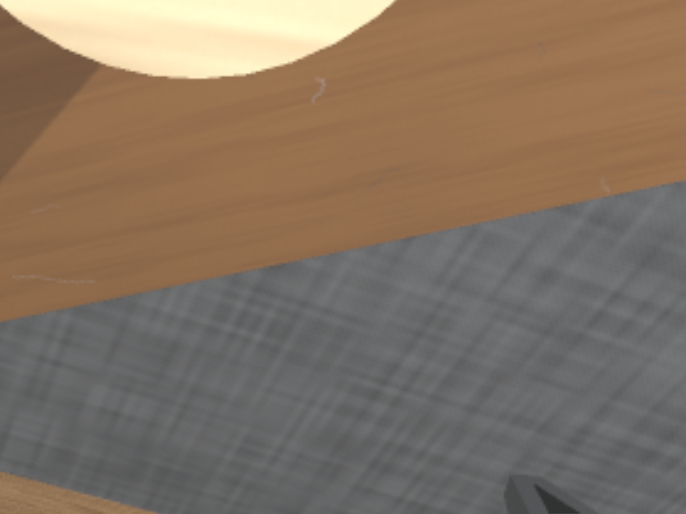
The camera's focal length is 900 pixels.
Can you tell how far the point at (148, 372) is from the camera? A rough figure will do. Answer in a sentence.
Its depth is about 9 in.
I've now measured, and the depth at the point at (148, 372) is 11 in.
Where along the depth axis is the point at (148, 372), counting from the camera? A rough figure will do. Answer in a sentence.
It's 11 in.
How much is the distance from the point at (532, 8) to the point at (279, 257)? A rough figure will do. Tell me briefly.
Straight line: 4 in.
